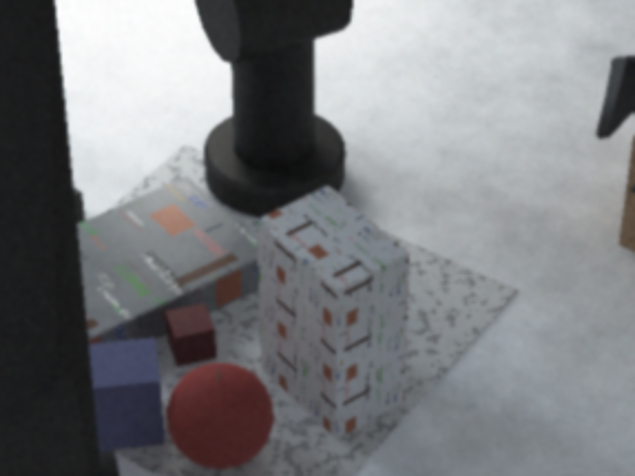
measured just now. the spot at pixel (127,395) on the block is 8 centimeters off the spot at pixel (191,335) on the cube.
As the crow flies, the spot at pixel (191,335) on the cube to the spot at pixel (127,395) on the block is 8 centimeters.
